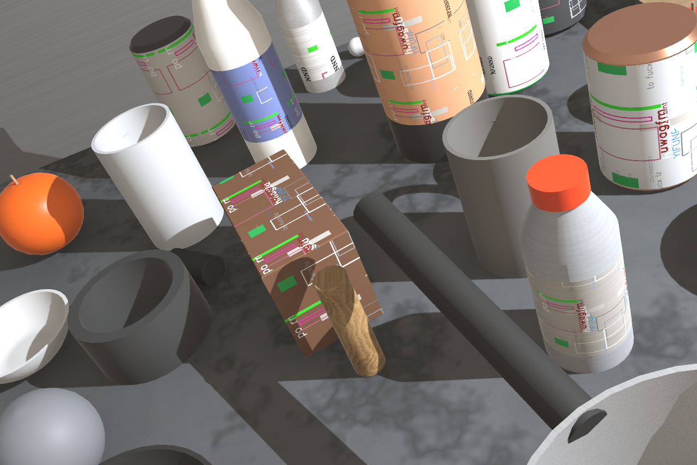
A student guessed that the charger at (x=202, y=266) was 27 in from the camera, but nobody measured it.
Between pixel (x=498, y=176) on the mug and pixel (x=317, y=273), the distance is 4.9 in.
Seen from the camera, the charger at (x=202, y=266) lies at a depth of 23.7 in.
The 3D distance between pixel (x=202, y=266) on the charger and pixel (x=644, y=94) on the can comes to 13.6 in.
